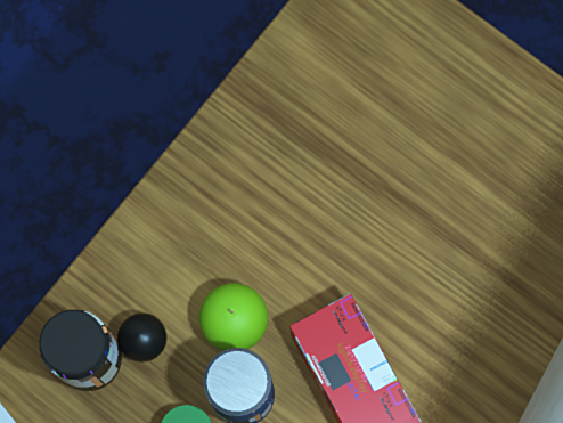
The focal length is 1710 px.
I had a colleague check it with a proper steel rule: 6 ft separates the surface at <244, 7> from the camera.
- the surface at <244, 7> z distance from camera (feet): 6
